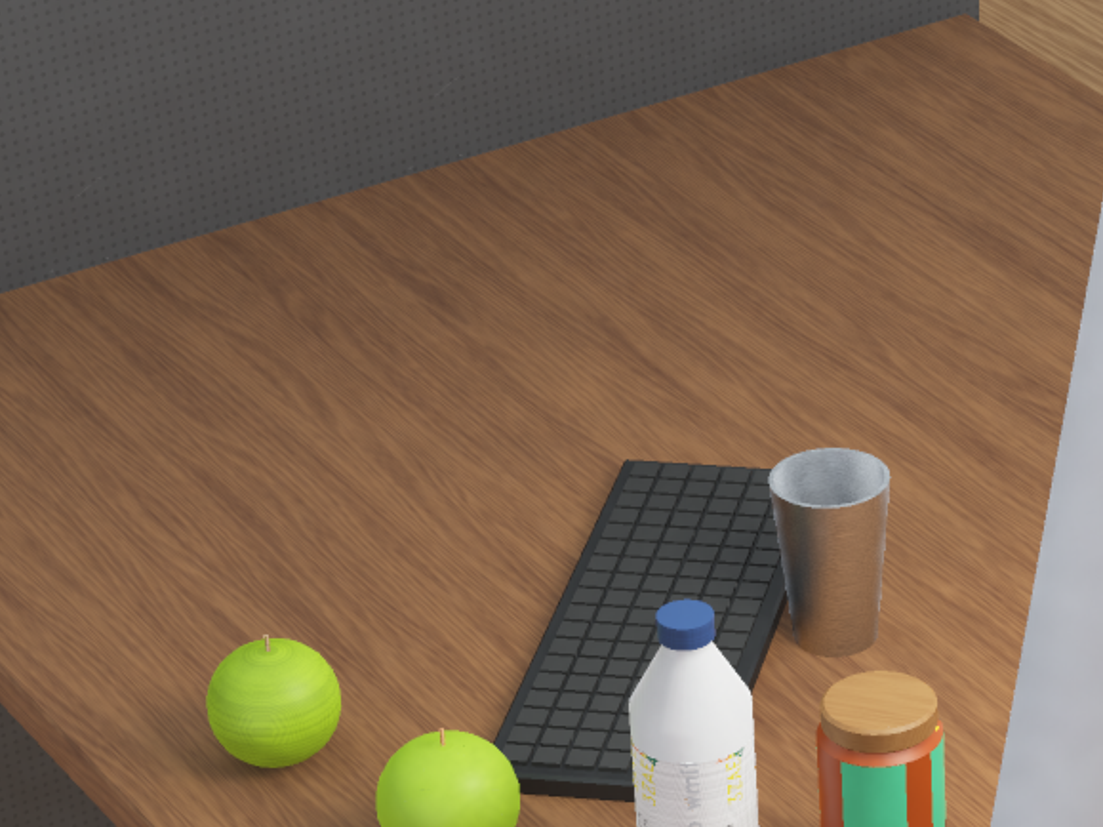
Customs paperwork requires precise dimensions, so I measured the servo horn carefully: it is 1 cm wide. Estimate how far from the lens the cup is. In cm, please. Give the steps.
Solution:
Real size ≈ 5.8 cm
Opposite edges: (782, 552), (882, 552)
Apparent size = 882 - 782 = 100 px
Focal length ≈ 4730 px
Depth = focal length * real size / apparent size = 4730 * 5.8 / 100 = 274.3 cm
